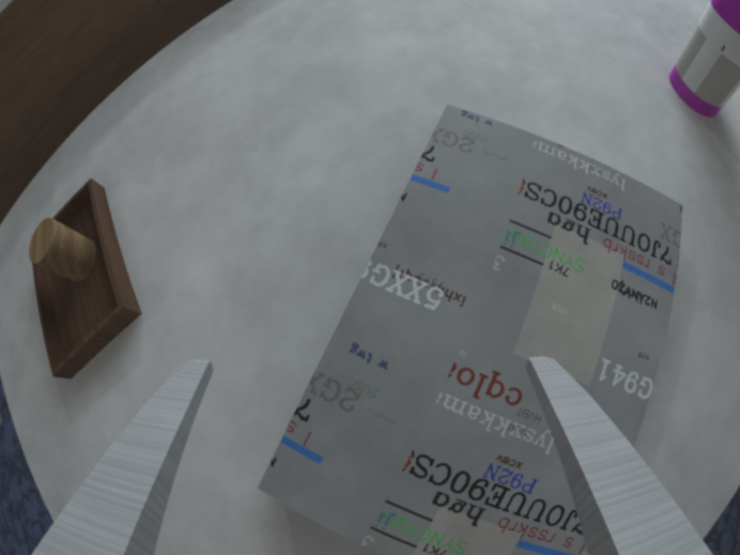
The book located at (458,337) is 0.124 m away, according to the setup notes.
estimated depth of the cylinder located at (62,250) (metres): 0.15
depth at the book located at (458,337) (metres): 0.124
